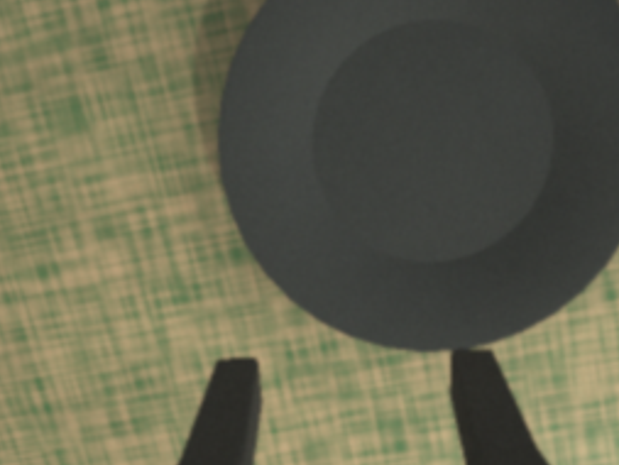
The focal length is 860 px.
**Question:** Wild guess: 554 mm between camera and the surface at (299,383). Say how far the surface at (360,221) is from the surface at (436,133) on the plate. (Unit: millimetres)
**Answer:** Just about 58 mm.

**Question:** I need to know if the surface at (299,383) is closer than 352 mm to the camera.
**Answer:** no

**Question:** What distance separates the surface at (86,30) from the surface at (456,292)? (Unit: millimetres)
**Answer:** I get 224 mm.

